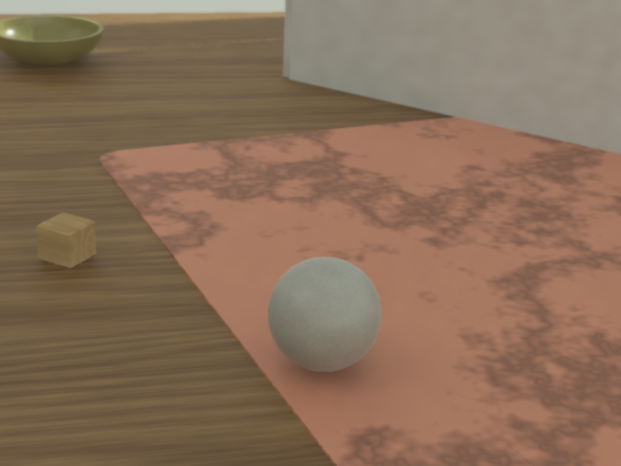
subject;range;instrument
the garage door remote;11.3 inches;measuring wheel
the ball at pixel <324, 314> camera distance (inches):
16
